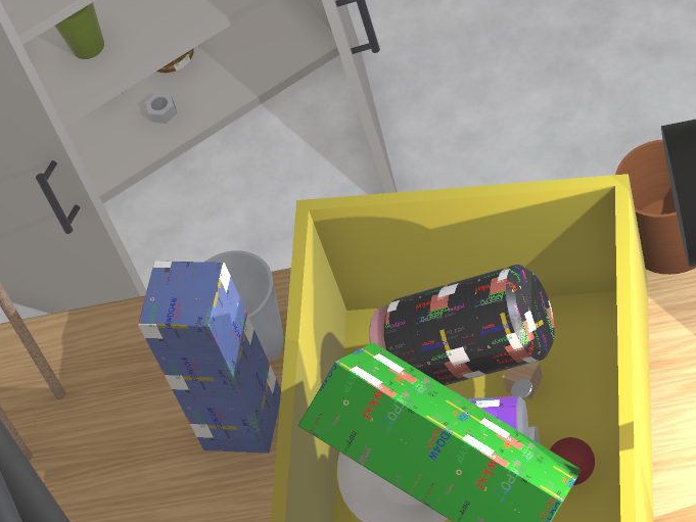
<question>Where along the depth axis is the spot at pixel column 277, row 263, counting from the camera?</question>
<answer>3.11 metres</answer>
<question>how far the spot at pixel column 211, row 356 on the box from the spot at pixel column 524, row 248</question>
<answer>0.31 metres</answer>
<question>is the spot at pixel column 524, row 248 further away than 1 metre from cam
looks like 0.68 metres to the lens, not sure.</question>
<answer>Yes</answer>
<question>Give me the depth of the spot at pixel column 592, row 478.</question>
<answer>2.01 metres</answer>
